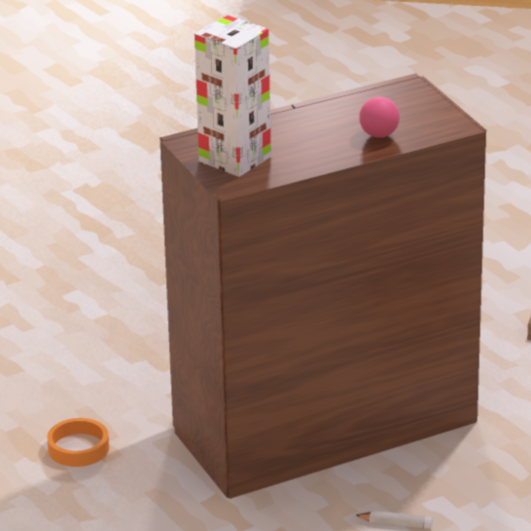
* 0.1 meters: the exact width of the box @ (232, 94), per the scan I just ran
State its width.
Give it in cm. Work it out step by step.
Actual size ≈ 10.0 cm (as stated)
So the width is 10.0 cm.
